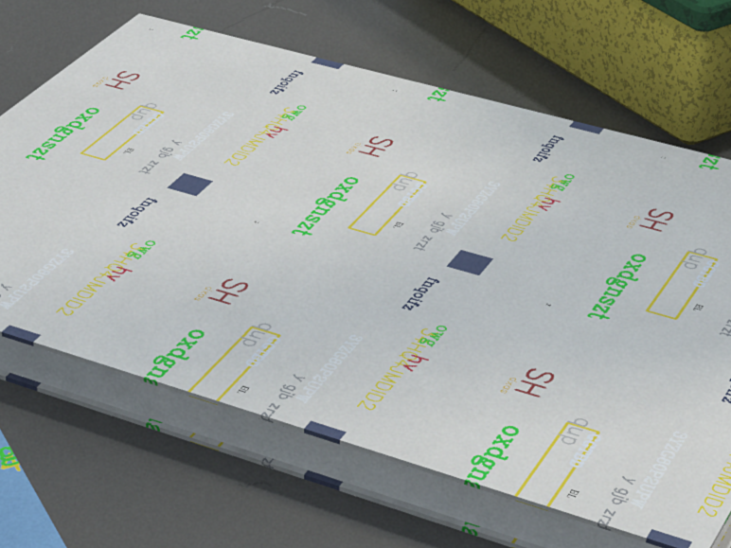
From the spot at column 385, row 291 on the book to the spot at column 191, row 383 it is 47 millimetres.
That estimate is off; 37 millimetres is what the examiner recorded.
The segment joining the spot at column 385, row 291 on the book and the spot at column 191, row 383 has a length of 37 millimetres.
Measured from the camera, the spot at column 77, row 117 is 373 millimetres away.
